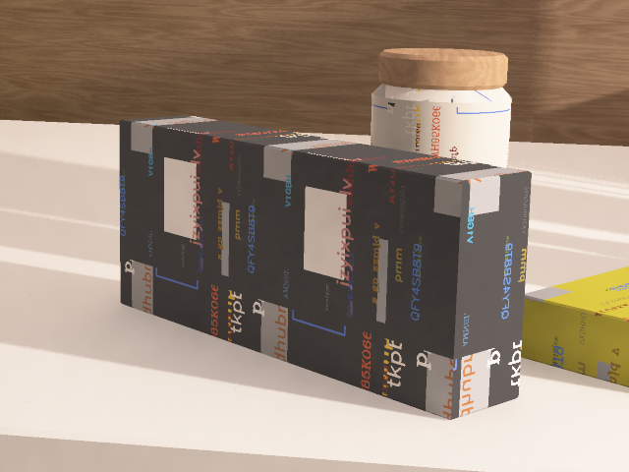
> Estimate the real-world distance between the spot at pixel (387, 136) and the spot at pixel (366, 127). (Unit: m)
2.904
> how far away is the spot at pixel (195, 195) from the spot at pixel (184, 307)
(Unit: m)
0.051
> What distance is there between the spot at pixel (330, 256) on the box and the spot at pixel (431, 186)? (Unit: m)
0.06
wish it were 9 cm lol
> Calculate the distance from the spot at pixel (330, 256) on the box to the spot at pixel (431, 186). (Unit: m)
0.06
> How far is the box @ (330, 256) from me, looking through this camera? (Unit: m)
0.493
